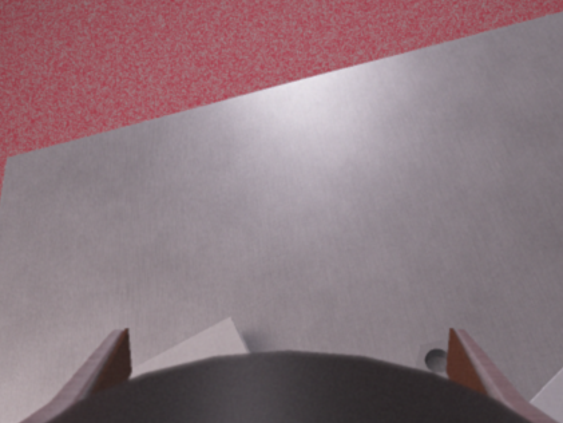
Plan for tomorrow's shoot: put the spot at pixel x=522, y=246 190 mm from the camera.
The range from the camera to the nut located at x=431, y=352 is 403 mm.
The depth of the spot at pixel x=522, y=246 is 441 mm.
